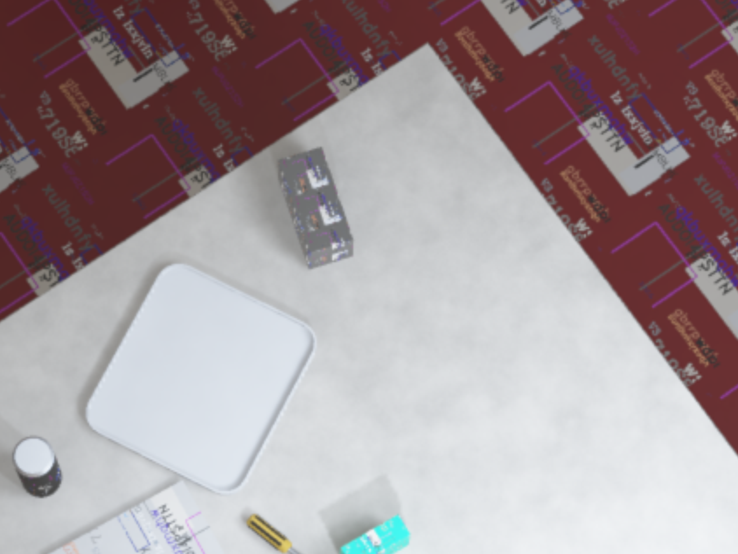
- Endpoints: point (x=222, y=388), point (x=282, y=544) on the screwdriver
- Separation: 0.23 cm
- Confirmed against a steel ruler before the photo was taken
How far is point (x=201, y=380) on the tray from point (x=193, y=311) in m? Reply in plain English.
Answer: About 0.09 metres, straight-line.
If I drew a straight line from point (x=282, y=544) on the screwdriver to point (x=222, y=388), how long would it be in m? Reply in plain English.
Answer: It looks closer to 0.23 metres, so I'd double-check that 0.23 cm.
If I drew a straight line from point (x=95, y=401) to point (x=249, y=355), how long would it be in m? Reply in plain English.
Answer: Looks like 0.21 metres.
